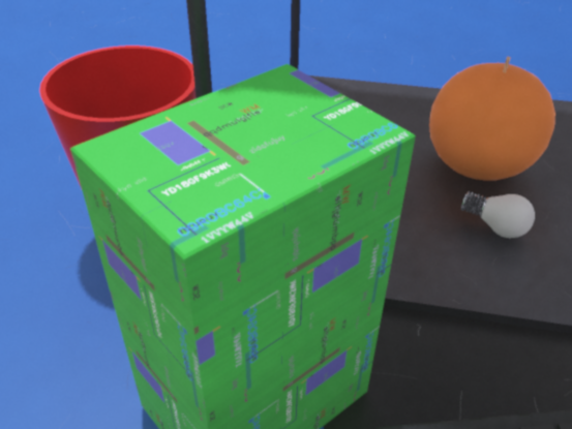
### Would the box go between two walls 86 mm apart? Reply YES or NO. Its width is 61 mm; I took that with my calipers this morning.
YES.

